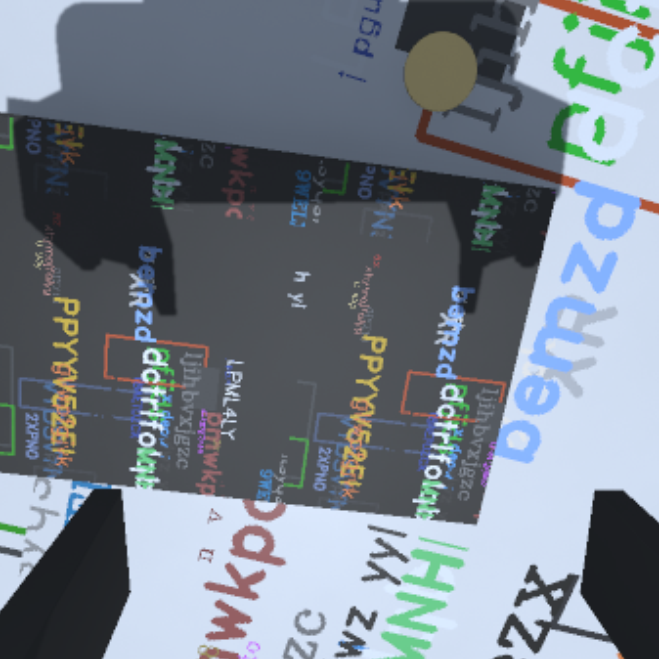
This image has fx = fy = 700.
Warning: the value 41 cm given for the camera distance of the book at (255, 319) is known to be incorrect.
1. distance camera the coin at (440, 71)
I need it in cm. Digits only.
23
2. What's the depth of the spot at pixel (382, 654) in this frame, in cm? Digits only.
29
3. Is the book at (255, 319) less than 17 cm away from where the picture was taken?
No.
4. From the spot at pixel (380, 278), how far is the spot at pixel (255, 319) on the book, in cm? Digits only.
4
